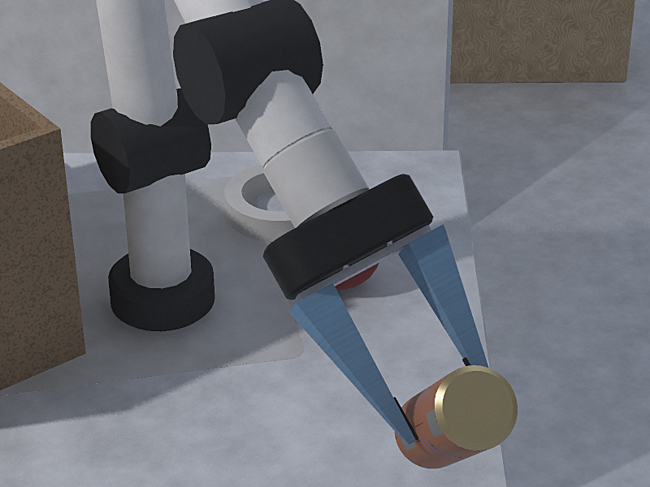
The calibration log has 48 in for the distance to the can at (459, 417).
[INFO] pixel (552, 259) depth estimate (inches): 154.9
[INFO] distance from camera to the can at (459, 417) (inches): 48
